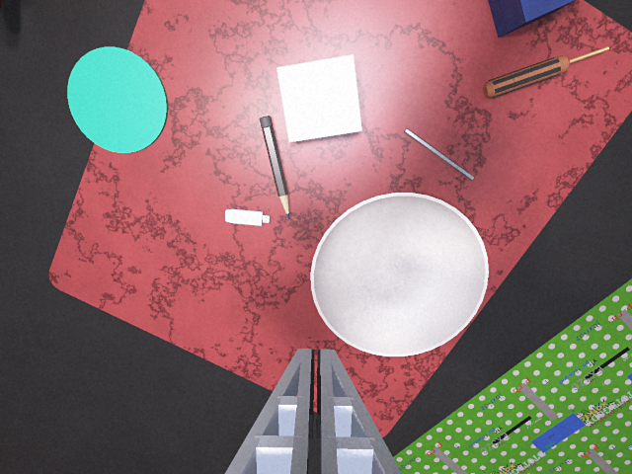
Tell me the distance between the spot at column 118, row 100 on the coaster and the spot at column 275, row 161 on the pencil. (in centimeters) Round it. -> 16
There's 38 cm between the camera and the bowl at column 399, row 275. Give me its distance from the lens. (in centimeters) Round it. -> 38
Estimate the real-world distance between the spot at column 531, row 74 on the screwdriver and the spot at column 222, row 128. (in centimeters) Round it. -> 28
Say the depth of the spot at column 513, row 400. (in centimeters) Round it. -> 128
